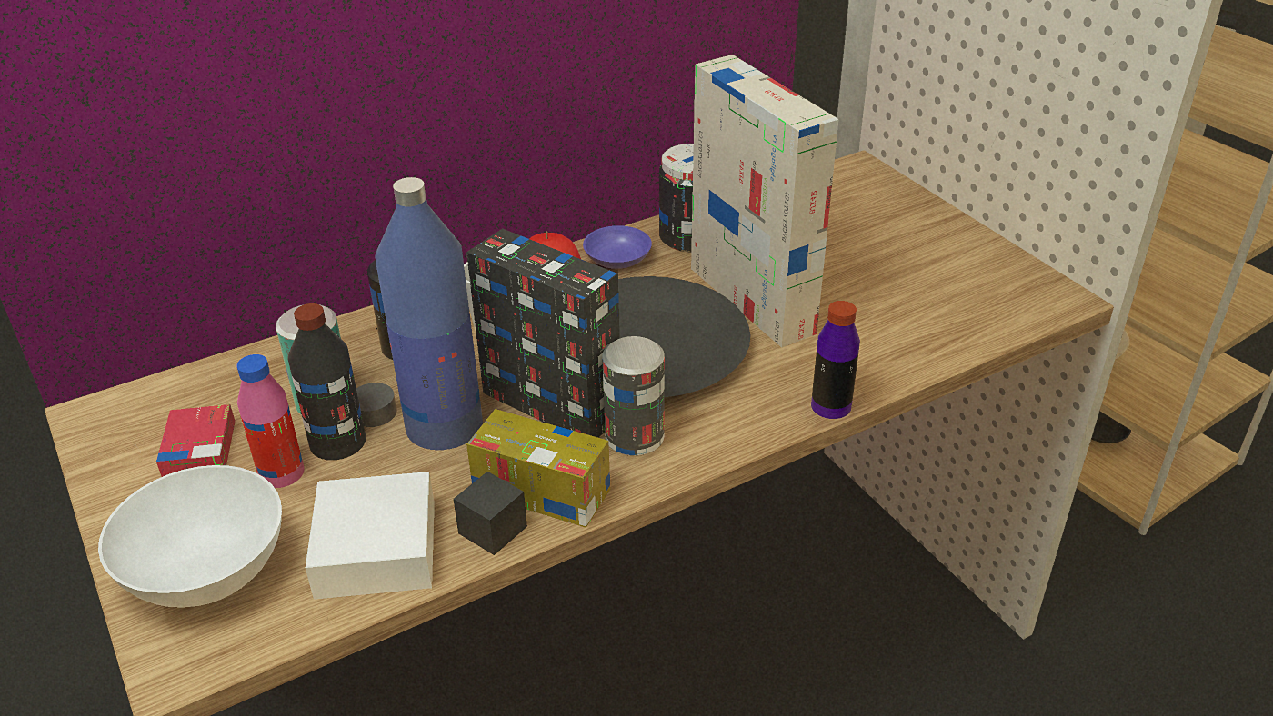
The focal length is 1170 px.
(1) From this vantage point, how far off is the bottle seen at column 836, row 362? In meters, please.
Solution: 1.291
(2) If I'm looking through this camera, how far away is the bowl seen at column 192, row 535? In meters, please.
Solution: 1.195
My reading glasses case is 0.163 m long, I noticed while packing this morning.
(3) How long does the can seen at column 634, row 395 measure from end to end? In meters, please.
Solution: 0.133
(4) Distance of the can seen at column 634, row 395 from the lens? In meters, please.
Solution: 1.236
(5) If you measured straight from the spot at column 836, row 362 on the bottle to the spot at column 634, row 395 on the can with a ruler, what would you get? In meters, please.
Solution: 0.231
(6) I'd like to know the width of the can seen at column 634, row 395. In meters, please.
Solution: 0.064
